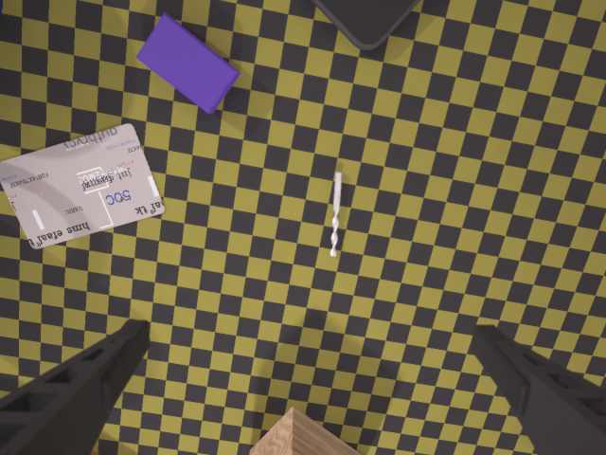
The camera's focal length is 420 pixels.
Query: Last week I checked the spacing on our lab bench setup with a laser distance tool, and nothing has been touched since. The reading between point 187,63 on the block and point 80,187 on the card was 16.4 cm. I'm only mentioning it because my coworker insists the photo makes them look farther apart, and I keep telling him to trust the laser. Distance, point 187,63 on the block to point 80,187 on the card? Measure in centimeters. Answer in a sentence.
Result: No need to estimate: it's 16.4 cm.
